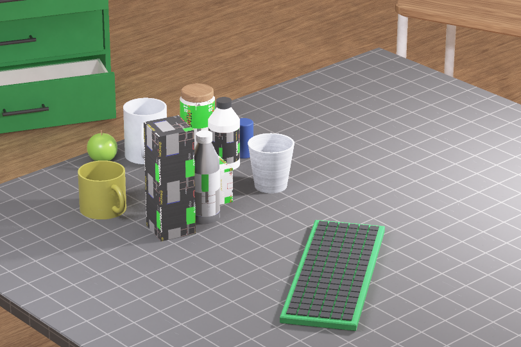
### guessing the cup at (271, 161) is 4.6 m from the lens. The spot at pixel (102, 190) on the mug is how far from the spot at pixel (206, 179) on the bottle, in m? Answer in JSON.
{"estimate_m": 0.2}

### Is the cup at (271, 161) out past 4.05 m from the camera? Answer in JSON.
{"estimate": false}

